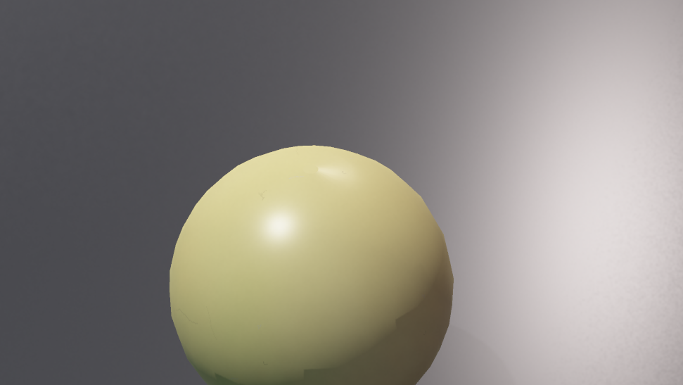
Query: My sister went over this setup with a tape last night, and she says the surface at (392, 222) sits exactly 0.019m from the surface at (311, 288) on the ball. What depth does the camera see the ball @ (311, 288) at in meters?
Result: The camera is 0.265 m from the ball @ (311, 288).
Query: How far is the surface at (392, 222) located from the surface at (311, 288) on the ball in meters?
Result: Based on your figure, 0.019 m.
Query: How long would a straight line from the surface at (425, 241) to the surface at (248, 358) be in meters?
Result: Straight line: 0.037 m.
